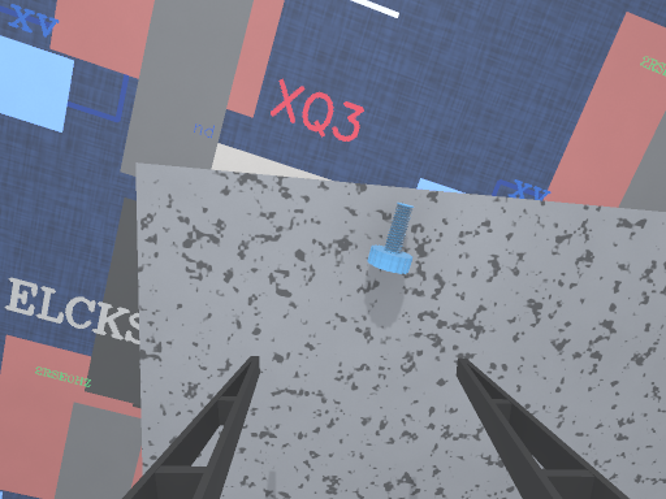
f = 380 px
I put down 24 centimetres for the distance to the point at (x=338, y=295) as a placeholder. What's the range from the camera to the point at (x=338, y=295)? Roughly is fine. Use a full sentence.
The point at (x=338, y=295) has a depth from the camera of 18 centimetres.
